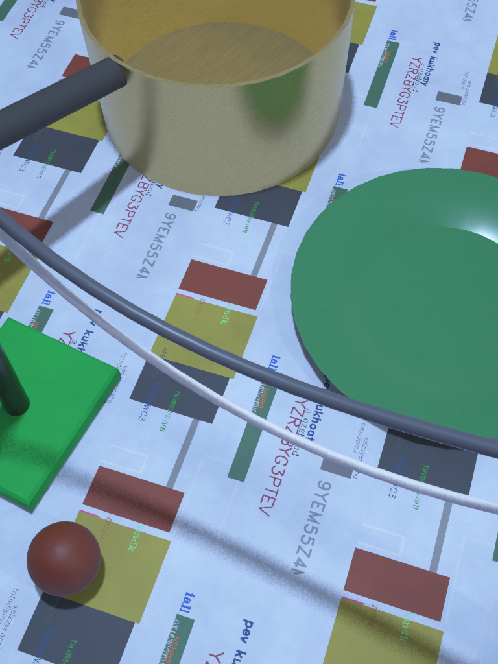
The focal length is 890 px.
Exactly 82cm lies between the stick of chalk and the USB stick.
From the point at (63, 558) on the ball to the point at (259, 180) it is 31.9cm.
